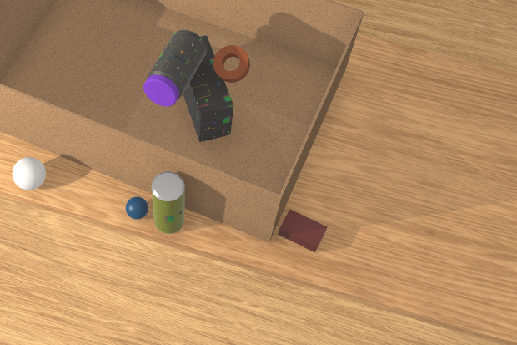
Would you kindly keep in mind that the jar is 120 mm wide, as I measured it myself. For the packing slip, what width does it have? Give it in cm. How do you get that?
Actual span ≈ 12.0 cm, as given
So the width is 12.0 cm.
